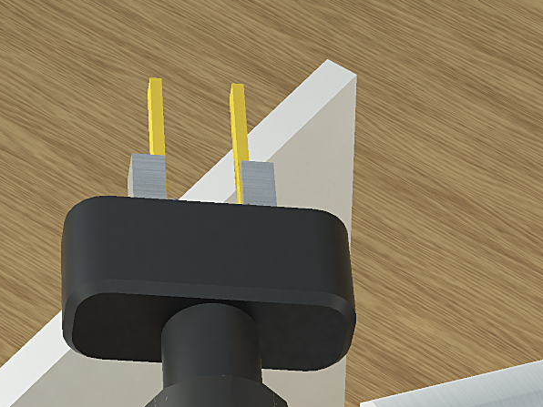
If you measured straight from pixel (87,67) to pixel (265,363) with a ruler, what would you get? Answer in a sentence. Measured in 3D, the distance from pixel (87,67) to pixel (265,363) is 5ft.
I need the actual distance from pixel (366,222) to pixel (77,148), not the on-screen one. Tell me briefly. Straight-line distance, pixel (366,222) to pixel (77,148): 0.9ft.
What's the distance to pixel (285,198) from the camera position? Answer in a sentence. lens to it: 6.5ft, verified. The camera is separated from pixel (285,198) by 6.5ft.
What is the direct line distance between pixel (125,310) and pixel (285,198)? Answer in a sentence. The straight-line distance between pixel (125,310) and pixel (285,198) is 1.2ft.
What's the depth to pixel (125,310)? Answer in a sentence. The depth of pixel (125,310) is 5.4ft.
